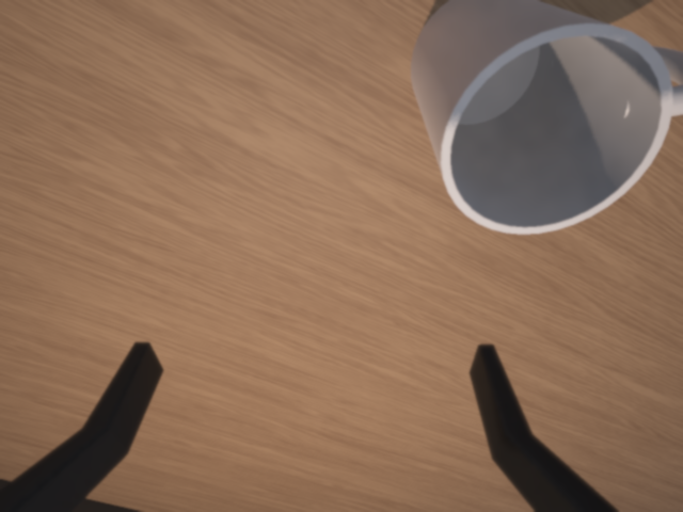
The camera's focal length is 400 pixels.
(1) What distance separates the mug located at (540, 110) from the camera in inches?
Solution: 7.8 inches
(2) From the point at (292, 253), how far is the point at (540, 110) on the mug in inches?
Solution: 7.2 inches
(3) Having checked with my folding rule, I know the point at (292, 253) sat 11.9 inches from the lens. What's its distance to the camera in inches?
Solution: 11.9 inches
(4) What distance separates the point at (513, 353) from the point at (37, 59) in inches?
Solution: 15.9 inches
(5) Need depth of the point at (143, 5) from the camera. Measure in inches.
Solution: 8.1 inches
